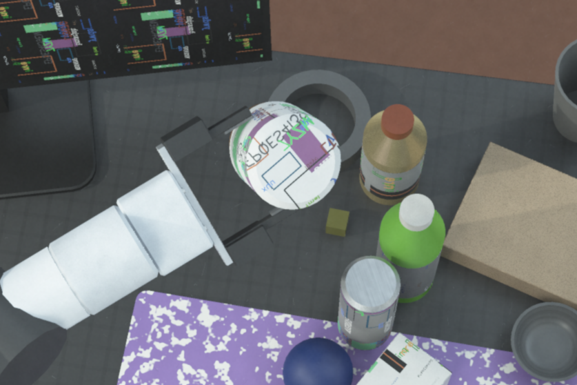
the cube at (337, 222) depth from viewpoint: 1.43 meters.
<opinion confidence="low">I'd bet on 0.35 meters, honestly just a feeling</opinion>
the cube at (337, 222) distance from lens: 1.43 meters.
